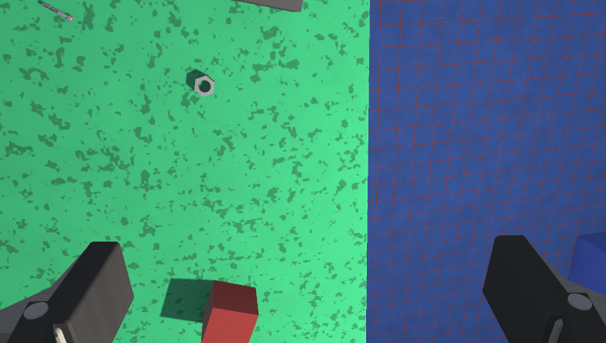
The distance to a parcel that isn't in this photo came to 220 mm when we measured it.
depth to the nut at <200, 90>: 369 mm
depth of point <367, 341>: 1351 mm
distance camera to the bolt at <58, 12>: 335 mm
